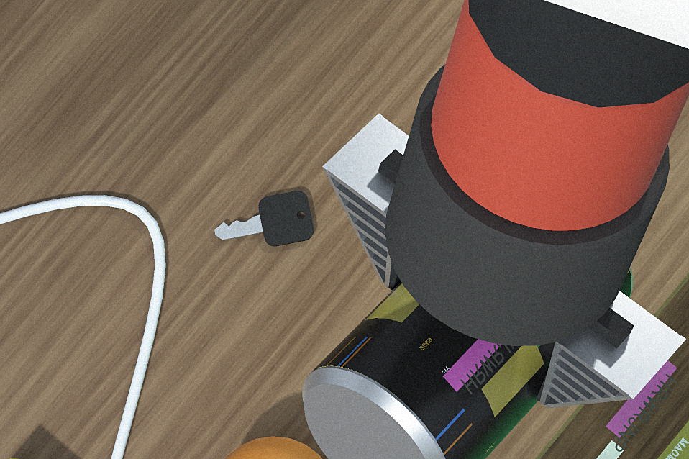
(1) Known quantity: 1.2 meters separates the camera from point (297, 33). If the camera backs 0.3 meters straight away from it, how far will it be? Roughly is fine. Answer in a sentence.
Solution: That would be 1.5 meters.
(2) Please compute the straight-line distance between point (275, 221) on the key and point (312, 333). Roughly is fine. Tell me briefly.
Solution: 0.06 meters
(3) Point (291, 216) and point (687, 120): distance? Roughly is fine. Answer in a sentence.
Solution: It comes to 0.19 meters.
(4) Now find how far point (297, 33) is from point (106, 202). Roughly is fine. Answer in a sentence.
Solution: I get 0.12 meters.
